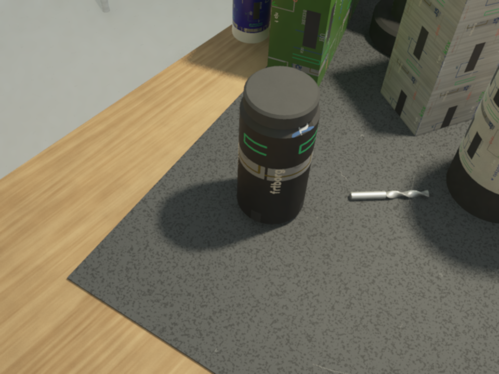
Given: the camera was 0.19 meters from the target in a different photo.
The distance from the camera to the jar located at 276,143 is 0.436 meters.
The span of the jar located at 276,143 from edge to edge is 0.061 meters.
